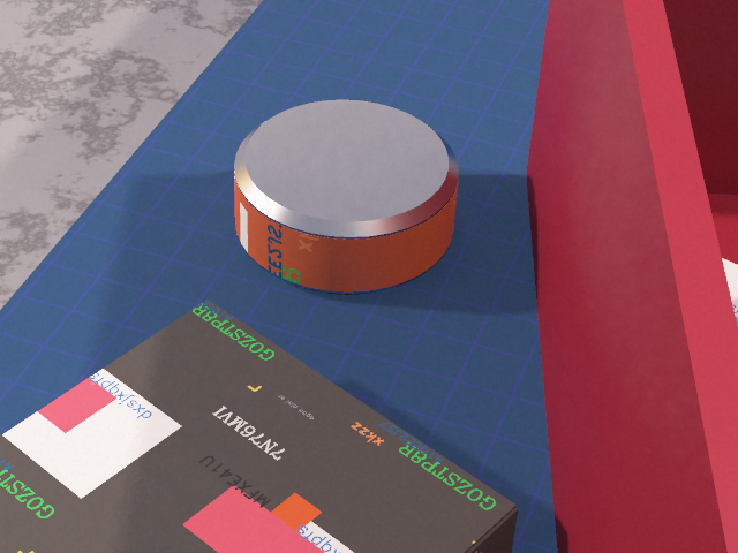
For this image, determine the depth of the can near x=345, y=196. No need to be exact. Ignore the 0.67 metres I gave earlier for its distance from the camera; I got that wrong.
0.56 metres

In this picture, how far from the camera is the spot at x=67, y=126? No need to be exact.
1.77 metres

